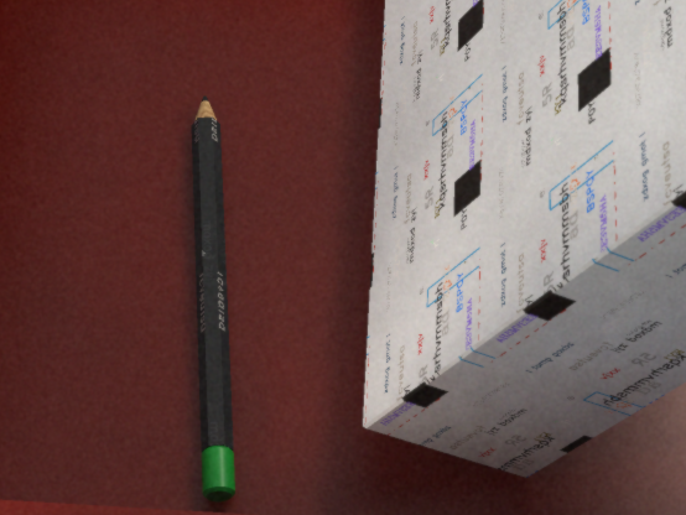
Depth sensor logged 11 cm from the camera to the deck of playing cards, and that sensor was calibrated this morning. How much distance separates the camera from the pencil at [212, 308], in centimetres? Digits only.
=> 54.9
